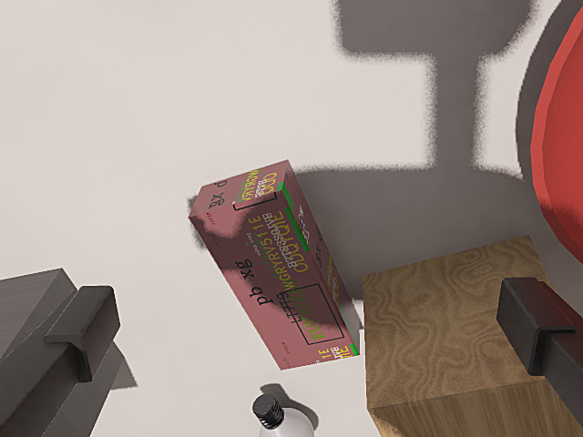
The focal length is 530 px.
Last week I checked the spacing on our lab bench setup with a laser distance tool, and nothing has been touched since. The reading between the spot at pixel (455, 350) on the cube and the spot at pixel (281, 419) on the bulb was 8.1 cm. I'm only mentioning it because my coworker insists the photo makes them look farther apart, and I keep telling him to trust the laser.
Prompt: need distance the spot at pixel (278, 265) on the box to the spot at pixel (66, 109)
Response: 6.6 cm

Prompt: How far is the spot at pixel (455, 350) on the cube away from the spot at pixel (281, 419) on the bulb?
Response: 8.1 cm

